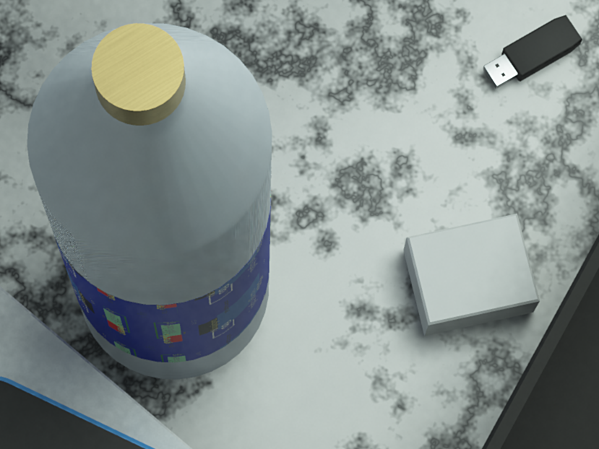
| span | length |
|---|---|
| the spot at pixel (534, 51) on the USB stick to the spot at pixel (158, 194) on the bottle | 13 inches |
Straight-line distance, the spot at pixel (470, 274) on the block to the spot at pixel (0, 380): 9 inches.
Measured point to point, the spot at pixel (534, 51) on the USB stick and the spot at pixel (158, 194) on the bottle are 13 inches apart.
